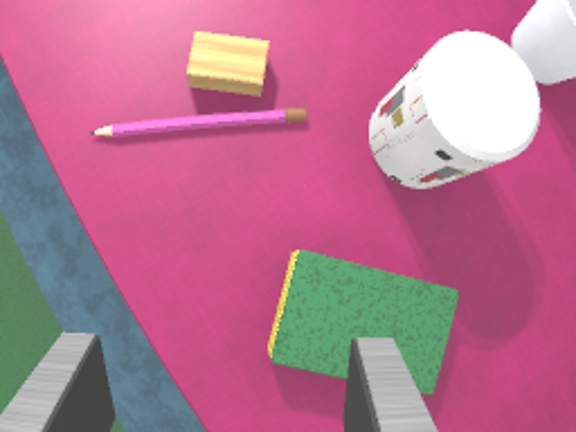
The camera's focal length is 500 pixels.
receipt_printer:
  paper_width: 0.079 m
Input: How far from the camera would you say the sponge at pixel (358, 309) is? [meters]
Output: 0.302 m
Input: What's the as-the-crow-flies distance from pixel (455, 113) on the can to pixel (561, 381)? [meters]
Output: 0.255 m
